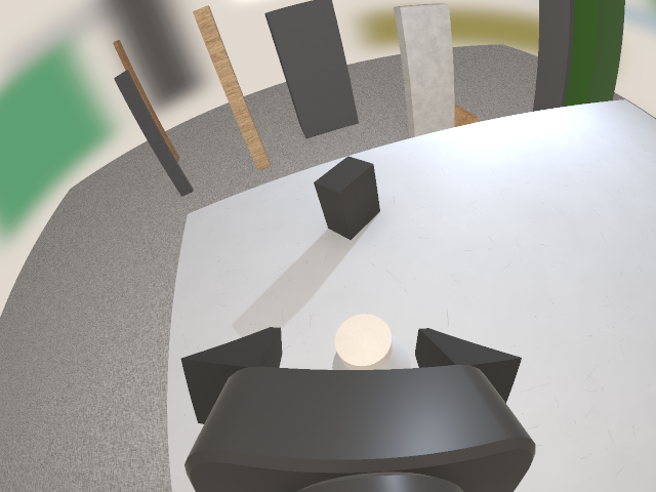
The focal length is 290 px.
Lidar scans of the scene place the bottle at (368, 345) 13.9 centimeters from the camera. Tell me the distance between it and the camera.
13.9 centimeters.
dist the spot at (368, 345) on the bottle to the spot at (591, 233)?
37.9 centimeters.
